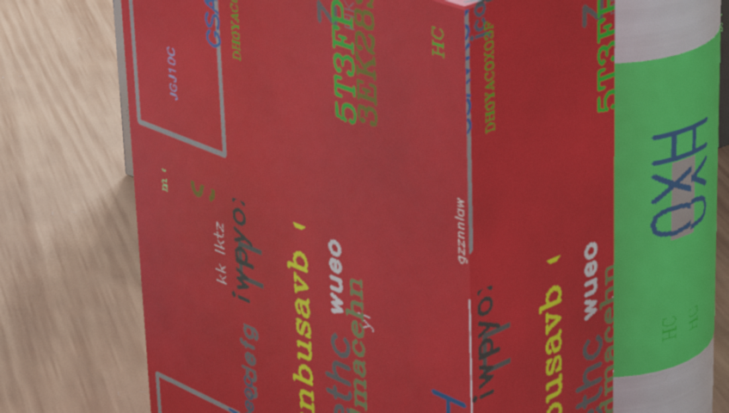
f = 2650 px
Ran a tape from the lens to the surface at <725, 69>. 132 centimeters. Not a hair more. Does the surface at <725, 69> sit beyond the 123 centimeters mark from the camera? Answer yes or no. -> yes
